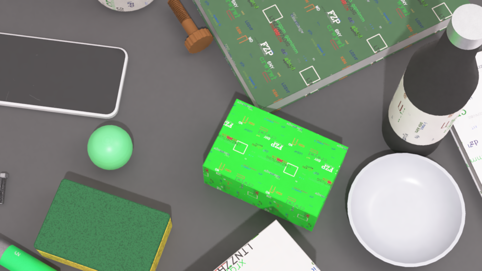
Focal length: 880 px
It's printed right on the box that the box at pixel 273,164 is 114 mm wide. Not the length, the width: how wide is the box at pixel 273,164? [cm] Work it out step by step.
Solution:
Physical size ~ 11.4 cm (as stated)
No estimate is needed, so the answer is 11.4 cm.
